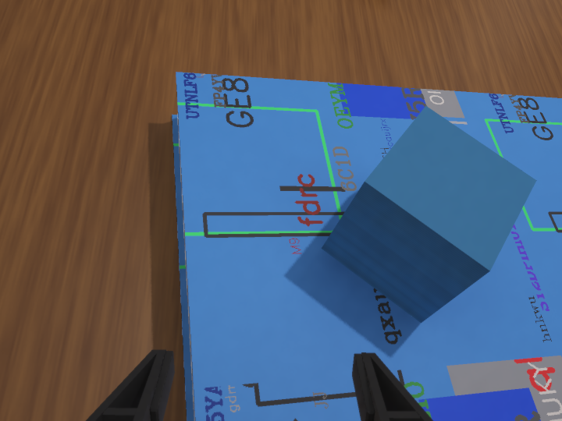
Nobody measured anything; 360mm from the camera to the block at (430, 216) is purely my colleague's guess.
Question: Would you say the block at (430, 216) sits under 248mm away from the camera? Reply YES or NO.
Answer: YES.

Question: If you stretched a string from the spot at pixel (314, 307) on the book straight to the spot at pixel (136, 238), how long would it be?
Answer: 66mm.

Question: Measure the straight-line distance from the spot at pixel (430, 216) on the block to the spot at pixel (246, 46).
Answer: 141mm.

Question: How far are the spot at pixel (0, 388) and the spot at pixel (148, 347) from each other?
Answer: 41mm.

